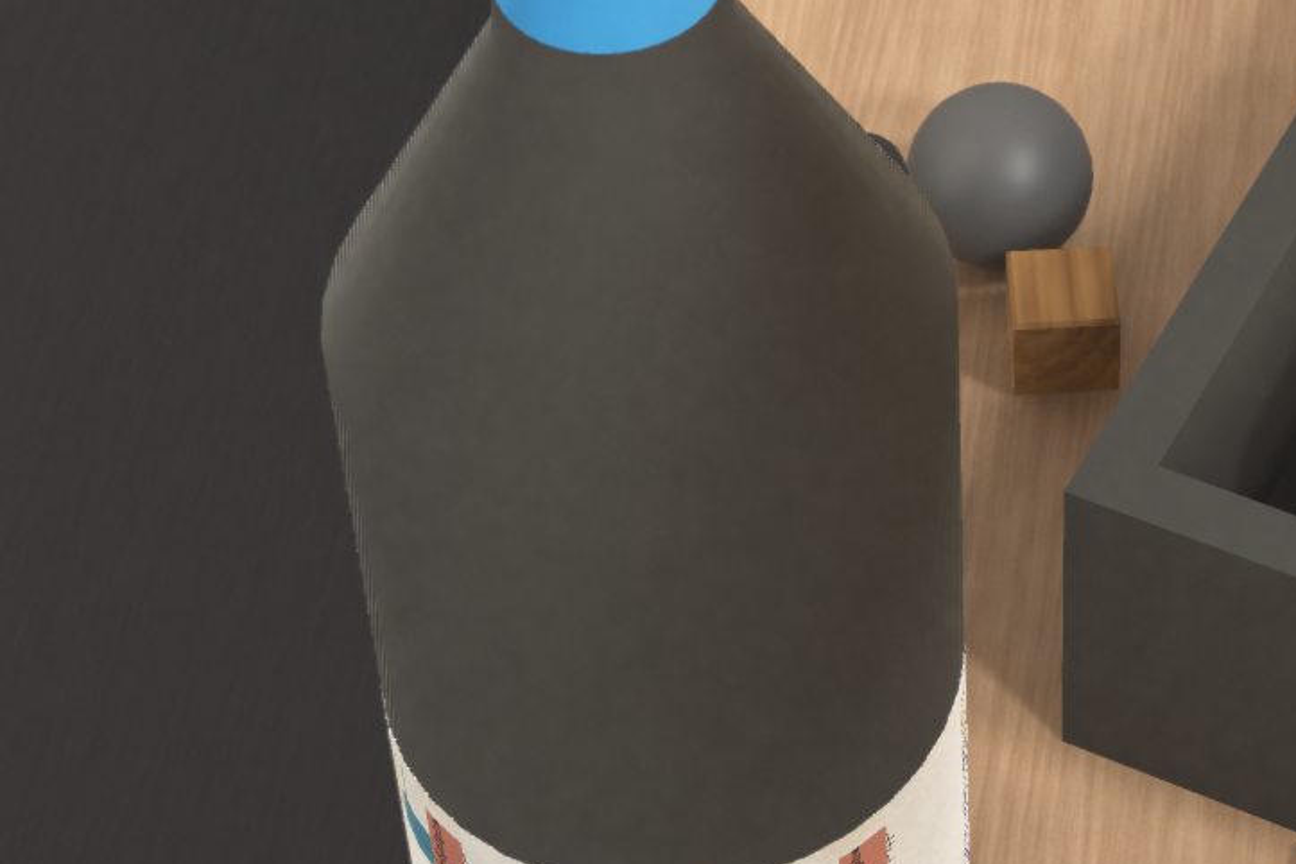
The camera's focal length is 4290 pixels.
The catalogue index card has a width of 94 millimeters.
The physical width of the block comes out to 23 millimeters.
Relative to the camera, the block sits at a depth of 876 millimeters.
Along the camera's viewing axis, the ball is 888 millimeters out.
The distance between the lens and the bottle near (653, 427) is 559 millimeters.
